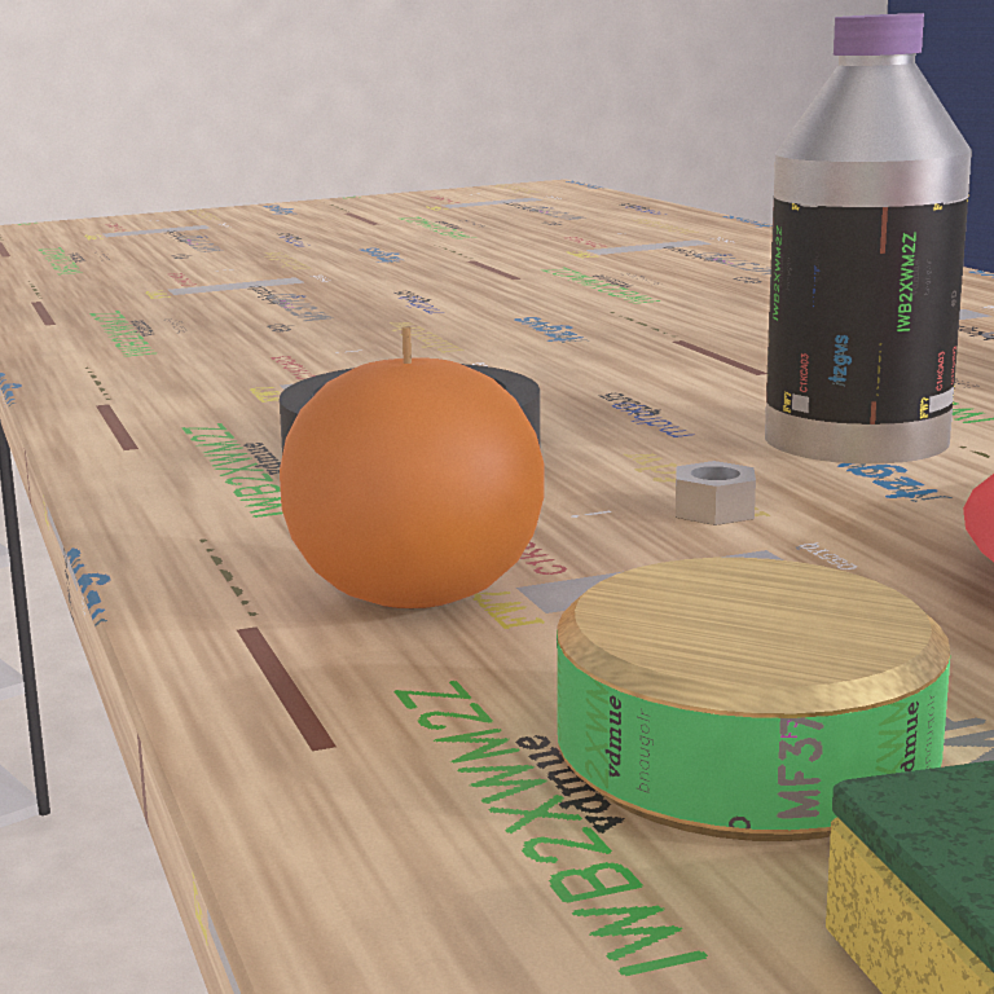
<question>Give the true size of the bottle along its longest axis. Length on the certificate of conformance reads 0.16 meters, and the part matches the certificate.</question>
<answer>The stated value is 0.16 meters.</answer>
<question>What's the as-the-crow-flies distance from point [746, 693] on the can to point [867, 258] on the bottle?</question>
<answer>I get 0.293 meters.</answer>
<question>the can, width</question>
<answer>0.083 meters wide.</answer>
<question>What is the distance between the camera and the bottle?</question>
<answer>0.567 meters.</answer>
